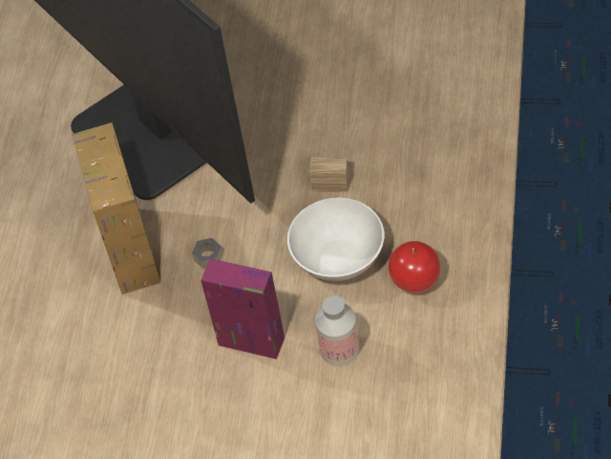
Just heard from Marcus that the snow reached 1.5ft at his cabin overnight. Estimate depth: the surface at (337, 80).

about 8ft

